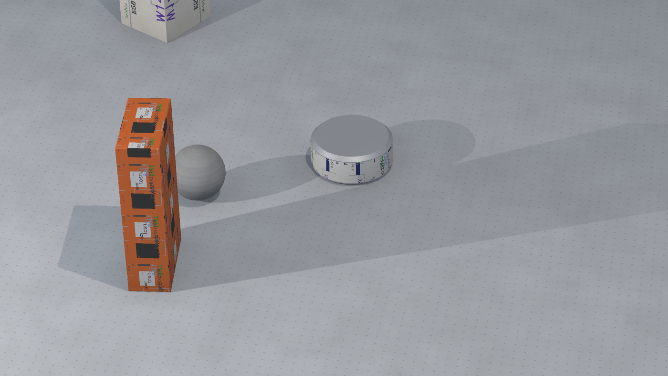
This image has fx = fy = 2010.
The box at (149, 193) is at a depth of 1.85 m.
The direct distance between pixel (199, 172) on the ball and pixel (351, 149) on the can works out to 0.16 m.
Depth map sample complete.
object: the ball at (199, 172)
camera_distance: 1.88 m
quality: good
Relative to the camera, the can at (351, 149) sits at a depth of 1.92 m.
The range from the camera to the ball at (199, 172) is 1.88 m.
